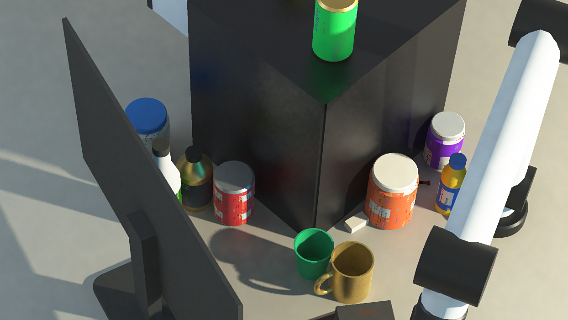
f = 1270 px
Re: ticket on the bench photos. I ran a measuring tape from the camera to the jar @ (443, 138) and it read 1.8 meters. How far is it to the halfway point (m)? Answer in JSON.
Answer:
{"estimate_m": 0.9}
